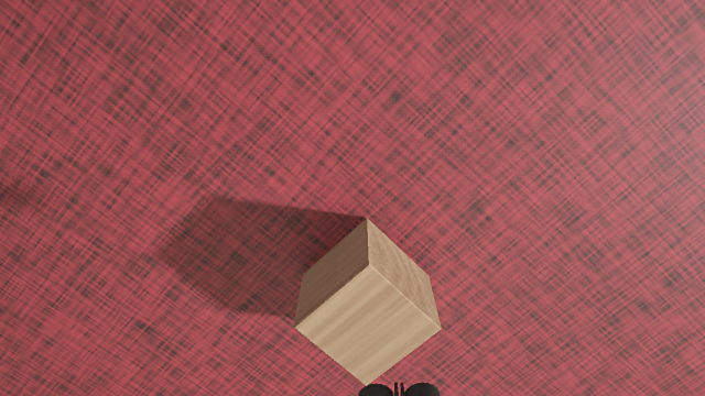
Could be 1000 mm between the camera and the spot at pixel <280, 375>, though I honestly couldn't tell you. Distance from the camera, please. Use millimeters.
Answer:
Approximately 227 mm
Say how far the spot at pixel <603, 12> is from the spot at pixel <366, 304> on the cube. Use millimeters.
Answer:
Approximately 123 mm
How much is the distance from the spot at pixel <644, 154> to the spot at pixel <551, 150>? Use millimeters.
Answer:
Approximately 34 mm
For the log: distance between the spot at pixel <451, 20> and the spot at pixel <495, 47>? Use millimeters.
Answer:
Approximately 18 mm
